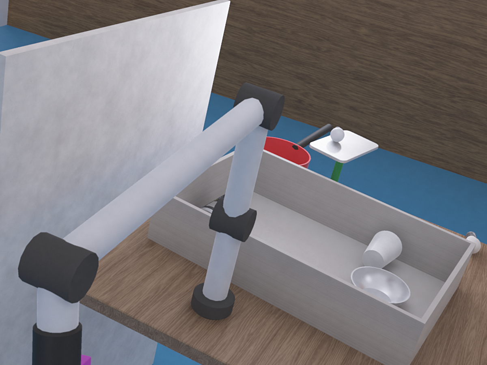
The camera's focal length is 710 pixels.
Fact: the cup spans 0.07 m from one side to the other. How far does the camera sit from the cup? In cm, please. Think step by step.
Actual span ≈ 7.0 cm (from the question)
Edge pixels: (369, 243), (394, 258)
Span in the image = √((394 − 369)² + (258 − 243)²) = 29 px
Depth = focal length × actual span / span in the image = 710 × 7.0 / 29 = 171.4 cm
